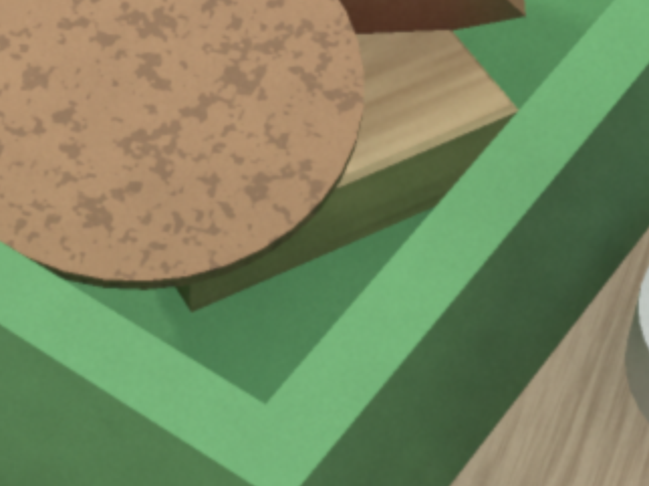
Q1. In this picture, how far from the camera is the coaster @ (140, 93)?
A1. Roughly 0.393 m.

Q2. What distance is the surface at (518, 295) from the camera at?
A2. Its depth is about 0.372 m.

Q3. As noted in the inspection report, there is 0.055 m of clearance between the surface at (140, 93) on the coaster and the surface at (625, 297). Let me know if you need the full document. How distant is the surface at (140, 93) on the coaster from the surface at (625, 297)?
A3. I get 0.055 m.

